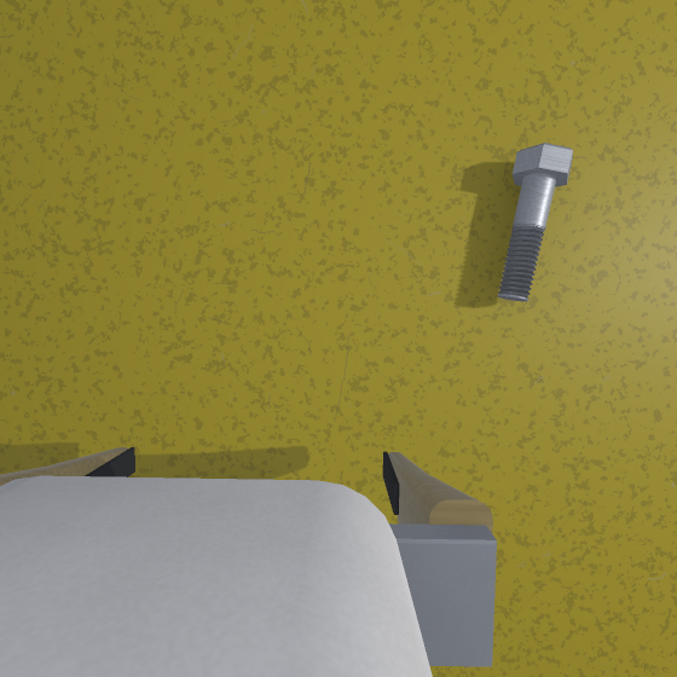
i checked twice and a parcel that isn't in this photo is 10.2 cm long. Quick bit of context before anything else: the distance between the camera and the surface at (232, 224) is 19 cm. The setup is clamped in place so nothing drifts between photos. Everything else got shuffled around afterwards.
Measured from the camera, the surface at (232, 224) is 19 cm away.
